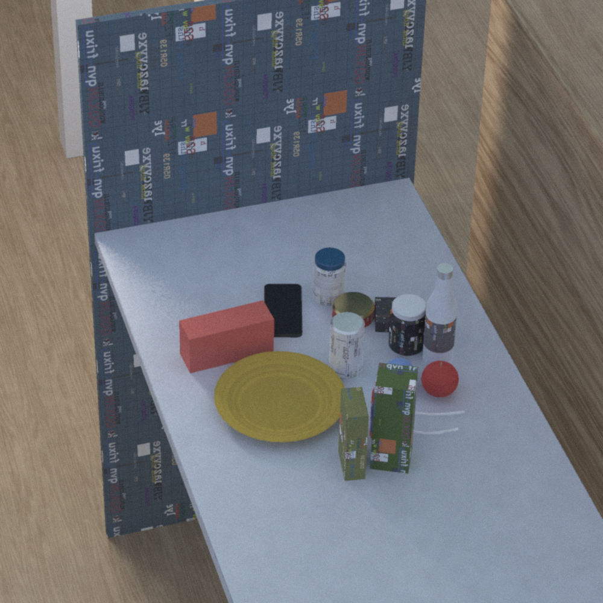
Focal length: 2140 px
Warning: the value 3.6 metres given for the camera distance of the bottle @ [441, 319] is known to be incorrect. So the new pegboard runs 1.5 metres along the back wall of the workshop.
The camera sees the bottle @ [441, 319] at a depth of 4.11 metres.
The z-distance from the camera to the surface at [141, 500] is 5.05 metres.
